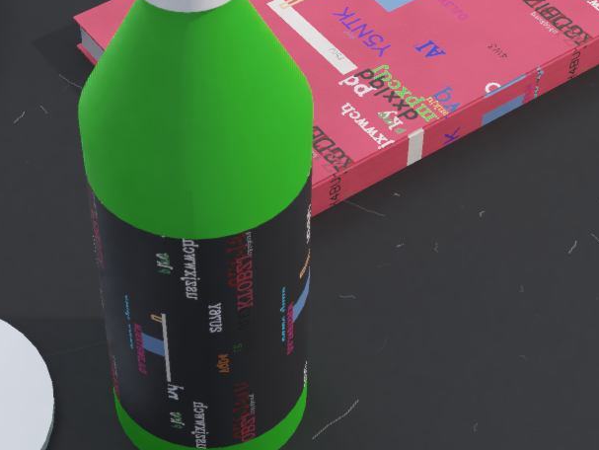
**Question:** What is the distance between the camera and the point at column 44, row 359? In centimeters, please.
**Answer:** Roughly 55.6 cm.

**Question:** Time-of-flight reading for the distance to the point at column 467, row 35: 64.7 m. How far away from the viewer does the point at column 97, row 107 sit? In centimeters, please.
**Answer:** It's roughly 43.1 cm from the lens.

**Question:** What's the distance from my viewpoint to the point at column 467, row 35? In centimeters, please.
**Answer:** That 64.7 m doesn't fit this picture. I'd estimate 64.7 cm.

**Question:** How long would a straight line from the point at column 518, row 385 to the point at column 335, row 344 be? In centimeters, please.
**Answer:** Around 6.5 cm.

